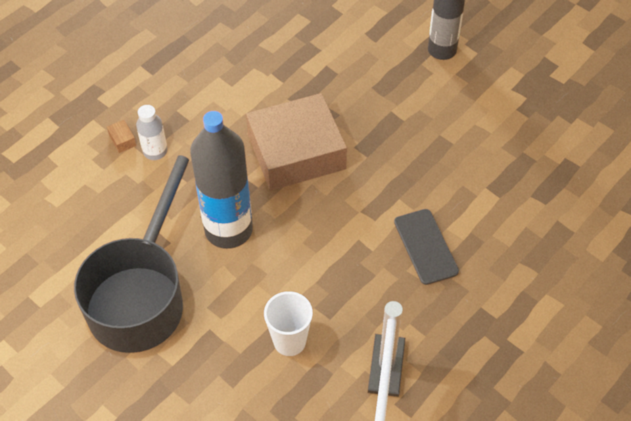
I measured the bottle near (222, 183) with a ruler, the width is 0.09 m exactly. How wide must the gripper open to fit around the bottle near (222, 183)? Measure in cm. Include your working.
True span ≈ 9.0 cm (as stated)
So the width is 9.0 cm.
